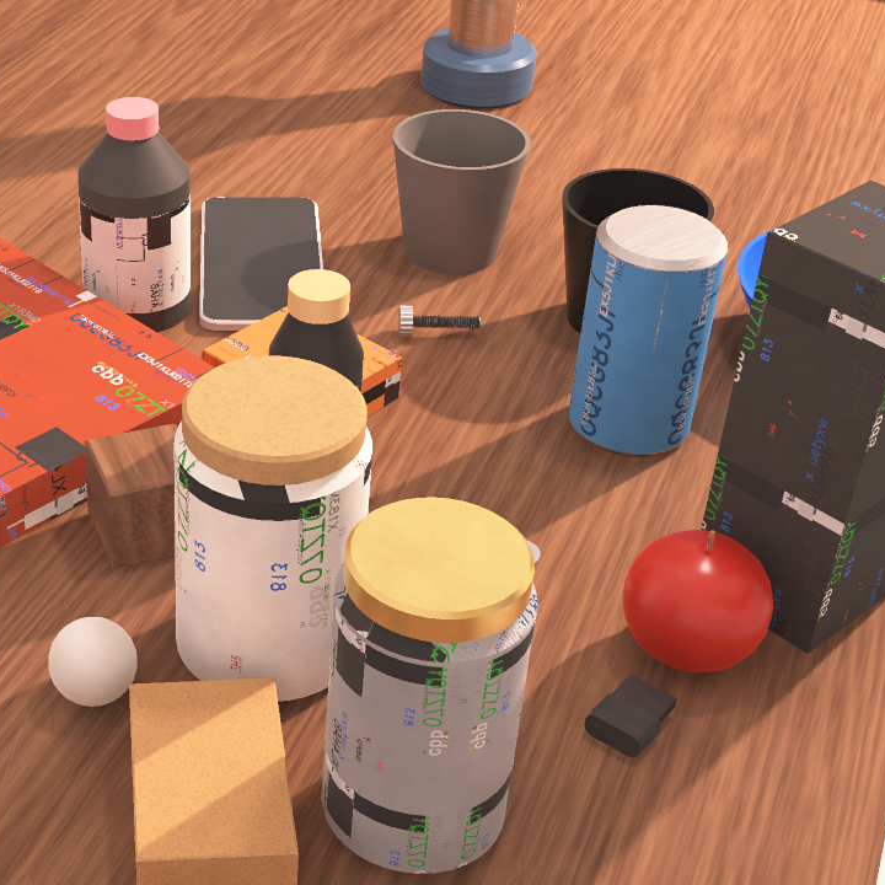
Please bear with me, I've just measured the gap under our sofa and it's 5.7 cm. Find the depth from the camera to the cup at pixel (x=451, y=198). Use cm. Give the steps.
Actual span ~ 7.1 cm
Opposite edges: (398, 191), (515, 191)
Apparent span = 515 - 398 = 117 px
Focal length ~ 1690 px
Distance = focal length * actual span / apparent span = 1690 * 7.1 / 117 = 102.6 cm
